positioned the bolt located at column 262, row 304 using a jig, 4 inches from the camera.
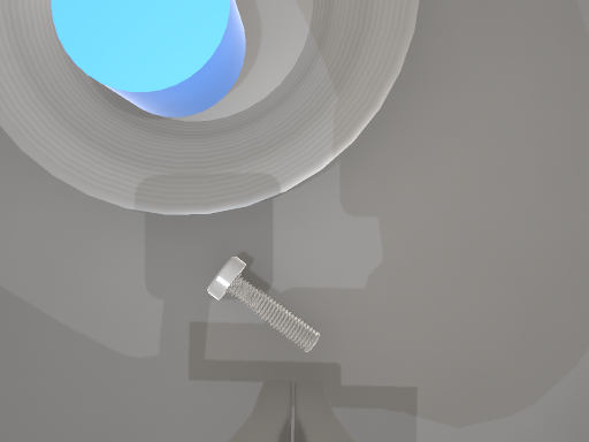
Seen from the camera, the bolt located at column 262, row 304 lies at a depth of 4 inches.
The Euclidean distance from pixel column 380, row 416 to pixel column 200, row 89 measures 4 inches.
